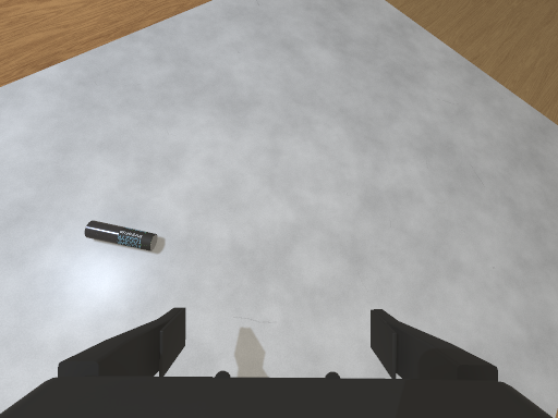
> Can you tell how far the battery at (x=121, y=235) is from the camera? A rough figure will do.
around 8 inches
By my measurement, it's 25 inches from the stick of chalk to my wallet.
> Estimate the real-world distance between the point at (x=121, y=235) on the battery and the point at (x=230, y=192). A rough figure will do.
around 4 inches
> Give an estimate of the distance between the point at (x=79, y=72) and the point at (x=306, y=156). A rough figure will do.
around 10 inches
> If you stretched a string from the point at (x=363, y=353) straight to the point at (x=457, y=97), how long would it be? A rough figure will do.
around 14 inches
